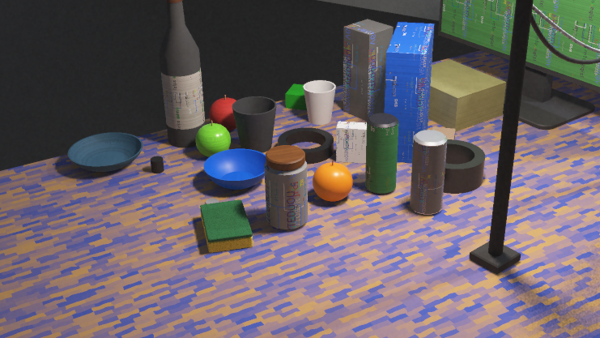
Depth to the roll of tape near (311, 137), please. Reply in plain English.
That's 1.53 m.
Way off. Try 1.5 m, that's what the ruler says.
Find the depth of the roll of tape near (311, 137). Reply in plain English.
Depth: 1.5 m.
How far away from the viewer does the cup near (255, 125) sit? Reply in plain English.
It's 1.43 m away.
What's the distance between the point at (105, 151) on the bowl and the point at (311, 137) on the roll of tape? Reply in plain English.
Straight line: 0.39 m.
